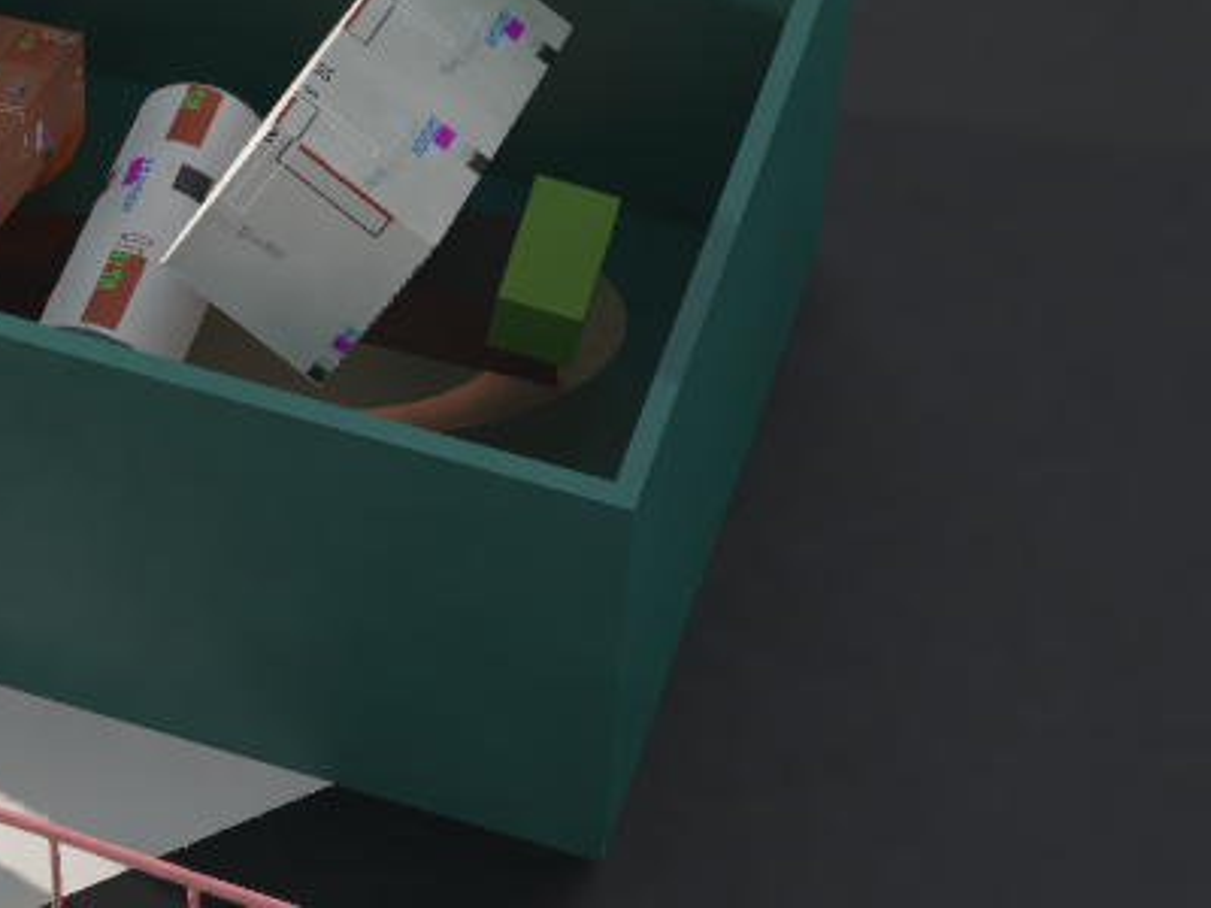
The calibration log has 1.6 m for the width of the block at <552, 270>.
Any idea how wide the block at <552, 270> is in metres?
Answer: About 0.03 m, going by the photo. Is 1.6 m a typo?
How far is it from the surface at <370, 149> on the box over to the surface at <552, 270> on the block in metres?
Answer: 0.1 m.
